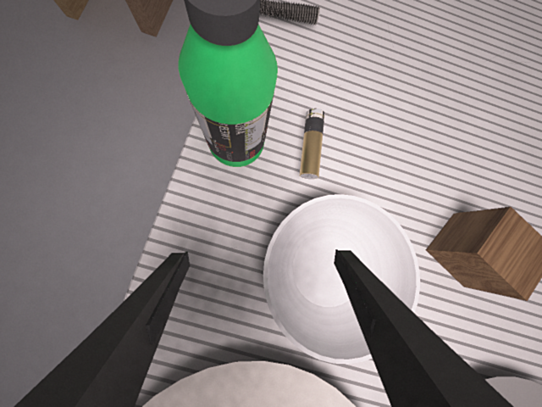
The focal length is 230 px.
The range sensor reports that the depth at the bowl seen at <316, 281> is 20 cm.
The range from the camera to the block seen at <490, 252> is 17 cm.
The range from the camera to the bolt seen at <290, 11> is 22 cm.
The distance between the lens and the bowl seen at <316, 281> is 20 cm.
